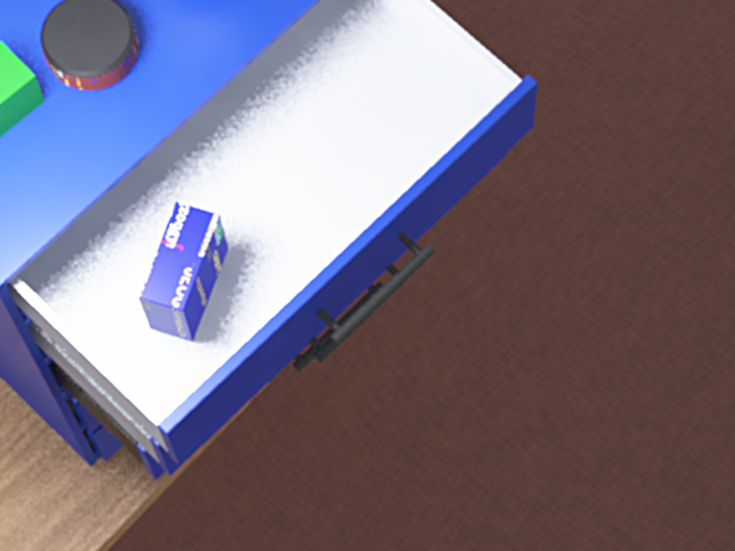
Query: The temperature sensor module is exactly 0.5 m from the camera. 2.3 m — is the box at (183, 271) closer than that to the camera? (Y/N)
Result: Y.
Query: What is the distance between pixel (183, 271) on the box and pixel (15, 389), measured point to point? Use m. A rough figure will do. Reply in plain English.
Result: It comes to 0.6 m.
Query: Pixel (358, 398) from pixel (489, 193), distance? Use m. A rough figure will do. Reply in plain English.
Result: Somewhere around 0.4 m.
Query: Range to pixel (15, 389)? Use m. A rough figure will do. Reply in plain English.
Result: Depth: 2.5 m.
